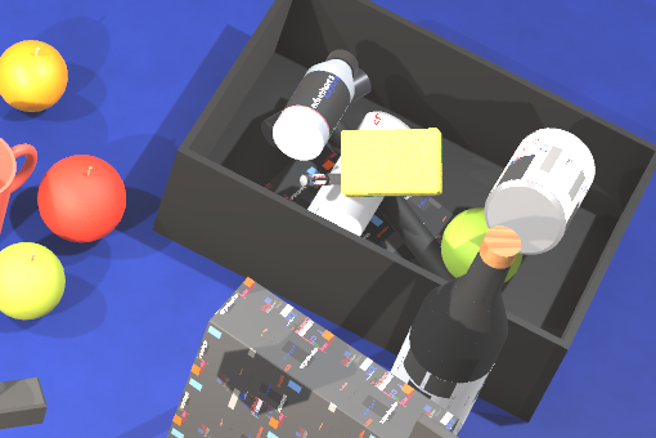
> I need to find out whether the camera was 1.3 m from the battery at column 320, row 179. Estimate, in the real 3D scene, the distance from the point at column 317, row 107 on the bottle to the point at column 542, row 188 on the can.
0.2 m
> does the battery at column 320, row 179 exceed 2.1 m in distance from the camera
yes
